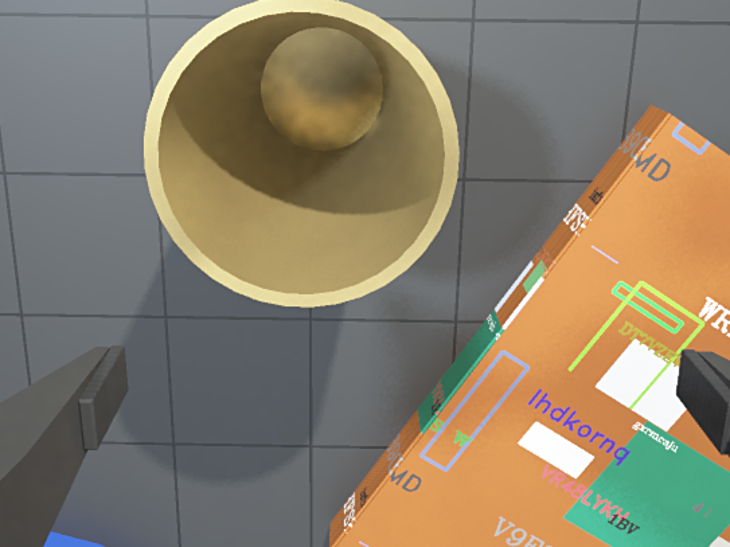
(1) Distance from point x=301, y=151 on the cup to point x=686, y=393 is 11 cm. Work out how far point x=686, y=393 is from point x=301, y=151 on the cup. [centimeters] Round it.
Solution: I'll go with the given 11 cm.
